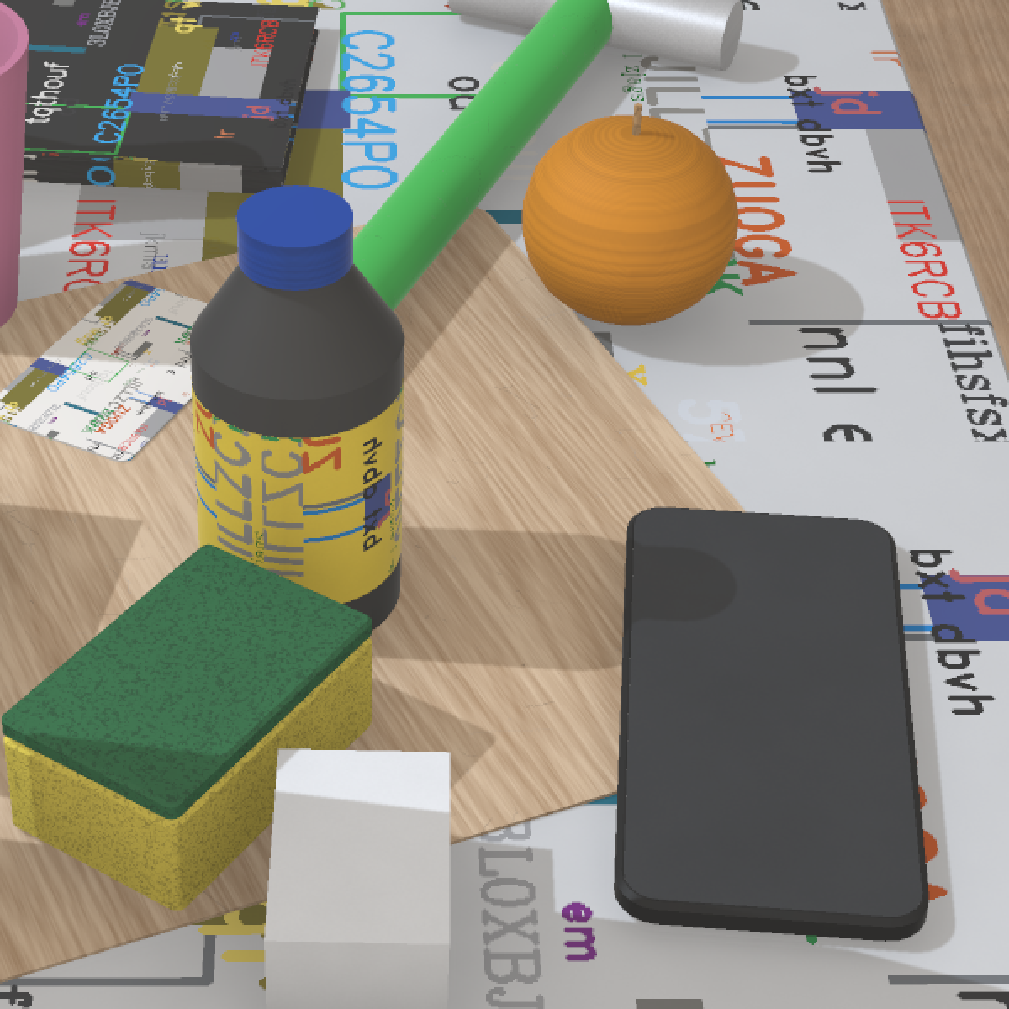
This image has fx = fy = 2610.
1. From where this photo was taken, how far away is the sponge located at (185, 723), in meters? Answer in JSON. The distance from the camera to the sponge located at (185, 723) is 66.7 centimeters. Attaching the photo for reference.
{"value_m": 0.667}
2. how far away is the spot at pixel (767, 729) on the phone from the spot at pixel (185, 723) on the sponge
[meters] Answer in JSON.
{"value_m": 0.162}
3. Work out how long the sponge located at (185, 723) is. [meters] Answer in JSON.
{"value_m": 0.096}
